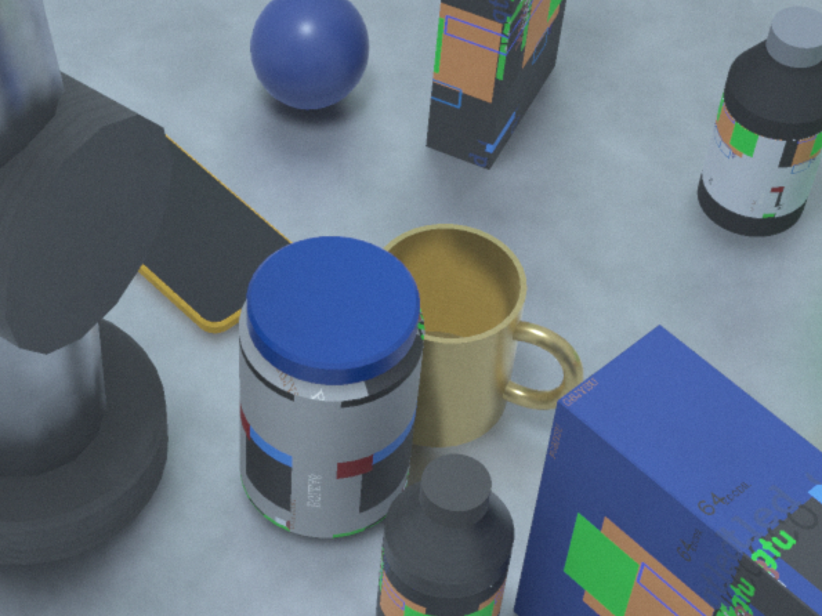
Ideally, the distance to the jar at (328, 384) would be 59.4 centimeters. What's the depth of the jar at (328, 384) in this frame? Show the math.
Physical size ≈ 8.1 cm
Opposite edges: (239, 386), (417, 386)
Size in pixels = 417 - 239 = 178 px
Focal length ≈ 2010 px
Depth = focal length × physical size / size in pixels = 2010 × 8.1 / 178 = 91.5 cm
